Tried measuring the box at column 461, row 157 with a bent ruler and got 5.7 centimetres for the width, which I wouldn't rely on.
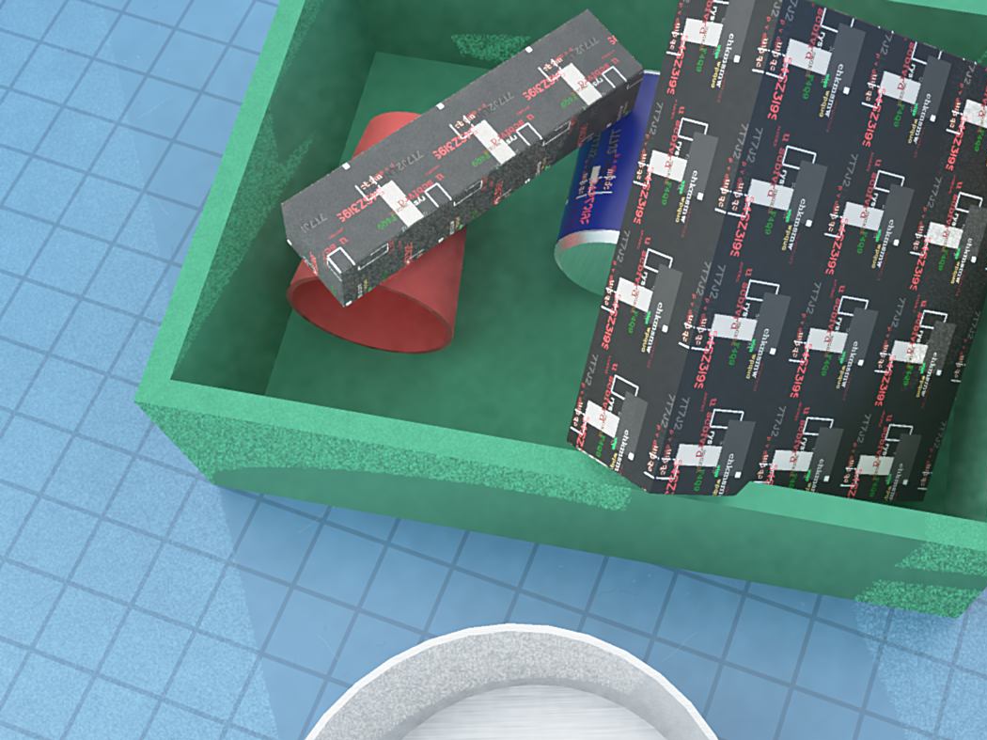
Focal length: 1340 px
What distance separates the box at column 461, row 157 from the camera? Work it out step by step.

Real size ≈ 5.6 cm
Edges: (433, 107), (497, 201)
Apparent size = √((497 - 433)² + (201 - 107)²) = 114 px
Distance = focal length × real size / apparent size = 1340 × 5.6 / 114 = 65.8 cm
